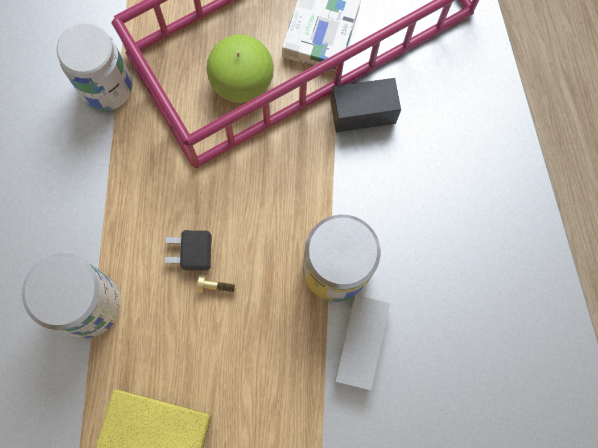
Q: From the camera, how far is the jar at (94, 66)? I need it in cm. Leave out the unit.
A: 82.4
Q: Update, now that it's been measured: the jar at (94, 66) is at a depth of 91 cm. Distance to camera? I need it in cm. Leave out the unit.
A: 91
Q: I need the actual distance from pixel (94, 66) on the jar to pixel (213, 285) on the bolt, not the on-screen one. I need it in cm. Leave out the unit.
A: 28.6
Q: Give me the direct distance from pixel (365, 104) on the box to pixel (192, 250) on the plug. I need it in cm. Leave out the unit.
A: 27.2
